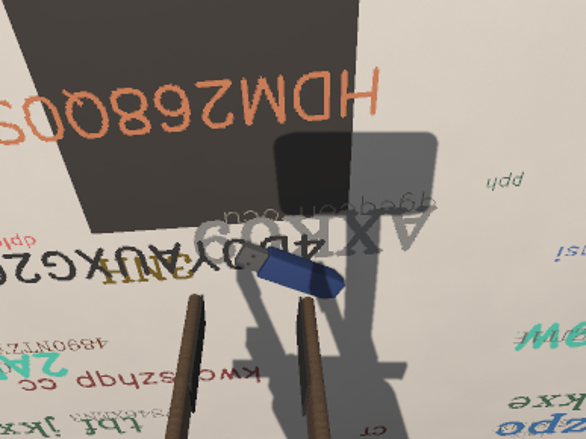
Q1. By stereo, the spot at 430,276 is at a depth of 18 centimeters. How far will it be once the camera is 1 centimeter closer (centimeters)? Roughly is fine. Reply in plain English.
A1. That comes to 17 centimeters.

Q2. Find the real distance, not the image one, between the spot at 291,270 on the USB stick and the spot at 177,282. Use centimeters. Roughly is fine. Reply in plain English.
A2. Straight line: 5 centimeters.

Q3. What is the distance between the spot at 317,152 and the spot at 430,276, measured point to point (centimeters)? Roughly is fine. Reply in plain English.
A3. I get 8 centimeters.

